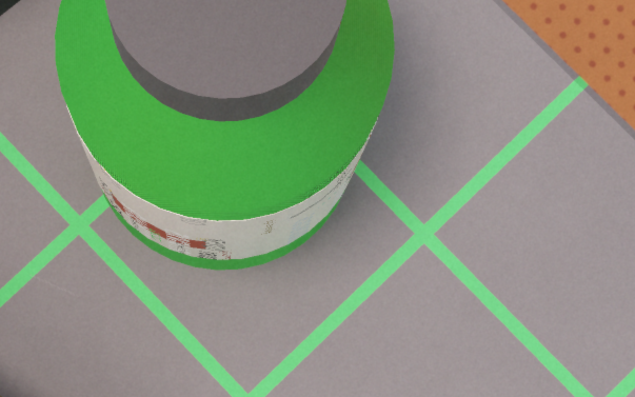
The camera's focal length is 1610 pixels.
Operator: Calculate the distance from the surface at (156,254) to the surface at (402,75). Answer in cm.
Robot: Estimated: 6 cm.
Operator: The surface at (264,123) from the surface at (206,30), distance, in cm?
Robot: Just about 2 cm.
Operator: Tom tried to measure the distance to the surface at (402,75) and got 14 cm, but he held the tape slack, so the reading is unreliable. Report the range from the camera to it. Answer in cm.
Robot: I'd estimate 29 cm.
